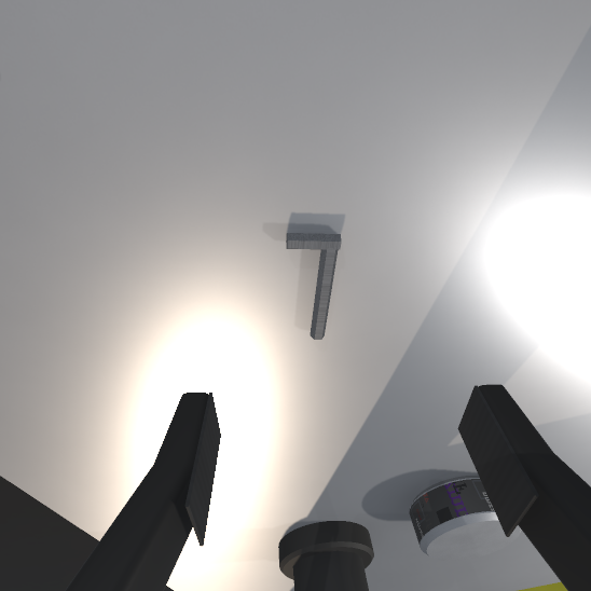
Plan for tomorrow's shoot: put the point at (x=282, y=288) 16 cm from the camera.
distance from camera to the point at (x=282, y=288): 17.9 cm
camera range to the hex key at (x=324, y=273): 16.8 cm
